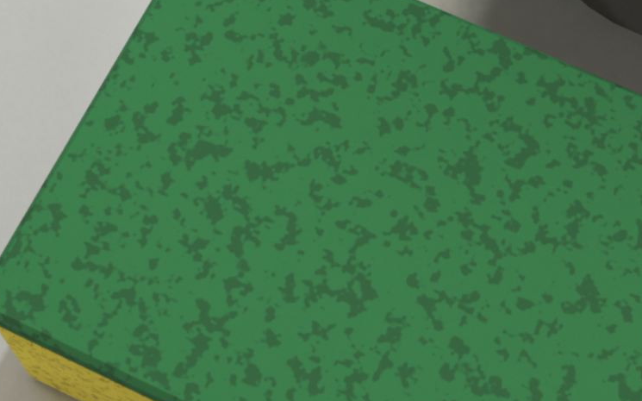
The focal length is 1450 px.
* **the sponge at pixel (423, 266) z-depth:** 20.6 cm
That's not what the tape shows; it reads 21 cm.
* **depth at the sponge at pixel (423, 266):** 21 cm
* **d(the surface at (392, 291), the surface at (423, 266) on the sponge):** 0.6 cm
